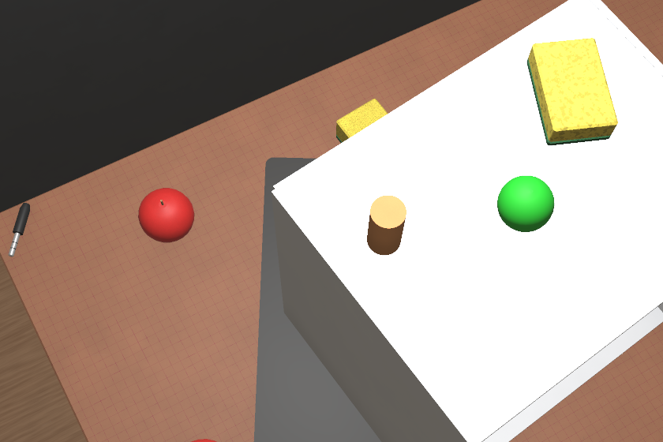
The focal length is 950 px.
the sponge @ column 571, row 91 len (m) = 0.1
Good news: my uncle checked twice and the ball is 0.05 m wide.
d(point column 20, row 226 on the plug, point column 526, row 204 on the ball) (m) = 0.7
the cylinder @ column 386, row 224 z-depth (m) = 0.81
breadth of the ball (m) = 0.05
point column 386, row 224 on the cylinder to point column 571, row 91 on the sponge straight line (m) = 0.24
